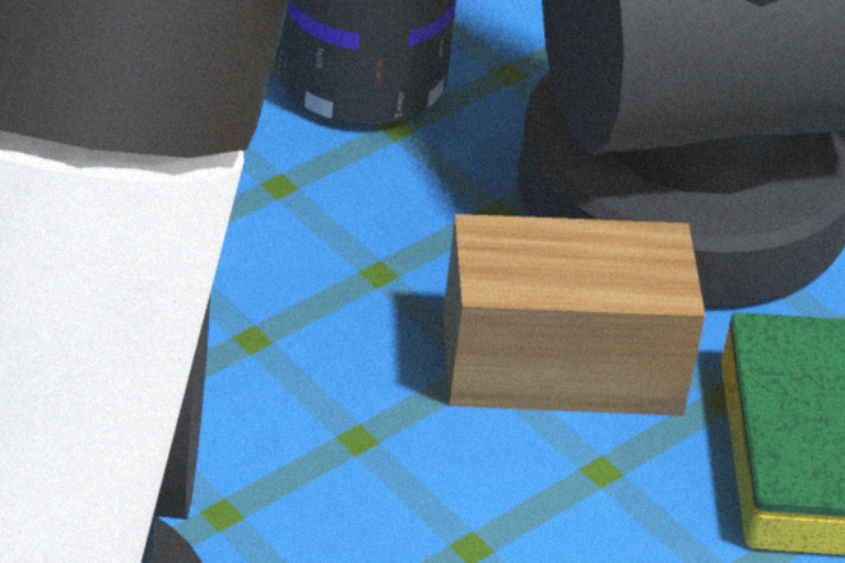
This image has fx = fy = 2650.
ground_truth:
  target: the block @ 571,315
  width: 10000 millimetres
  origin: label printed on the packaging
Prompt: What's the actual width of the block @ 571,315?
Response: 10000 millimetres can't be right. It looks like about 89 millimetres.

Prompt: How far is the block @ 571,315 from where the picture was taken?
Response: 909 millimetres

